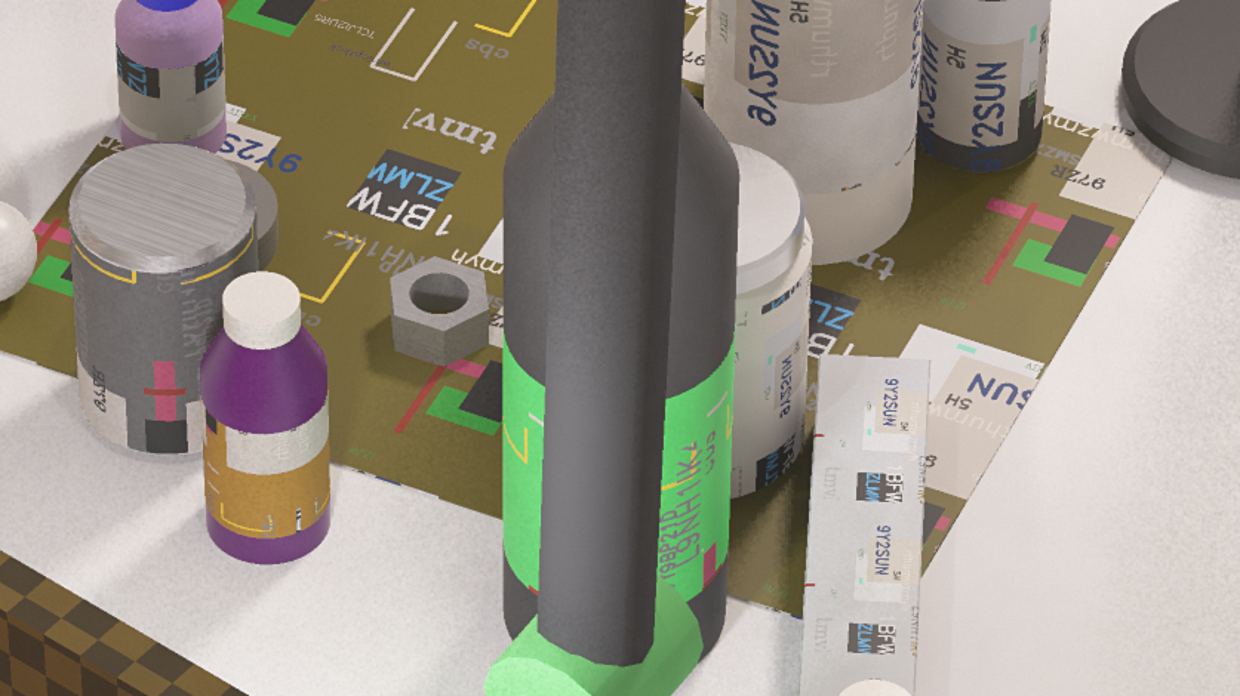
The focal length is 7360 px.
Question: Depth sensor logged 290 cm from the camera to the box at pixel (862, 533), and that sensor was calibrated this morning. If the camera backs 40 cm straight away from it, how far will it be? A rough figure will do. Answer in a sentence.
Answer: That would be 330 cm.

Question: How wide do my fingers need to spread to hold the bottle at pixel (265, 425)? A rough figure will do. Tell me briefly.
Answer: 5 cm

